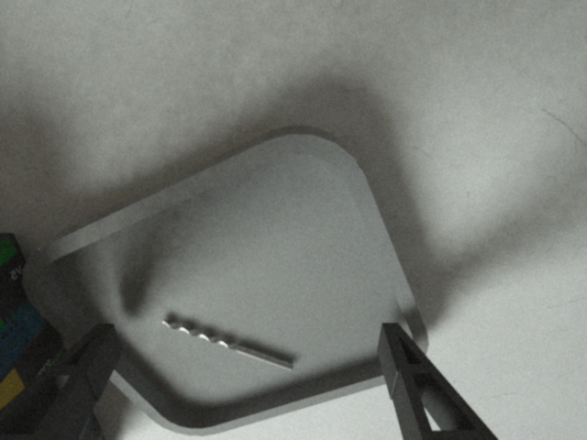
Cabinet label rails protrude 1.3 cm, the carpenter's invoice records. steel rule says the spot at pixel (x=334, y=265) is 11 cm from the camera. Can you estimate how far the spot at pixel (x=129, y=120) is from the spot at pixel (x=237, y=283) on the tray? About 5.7 cm
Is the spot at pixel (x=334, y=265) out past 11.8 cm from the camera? No
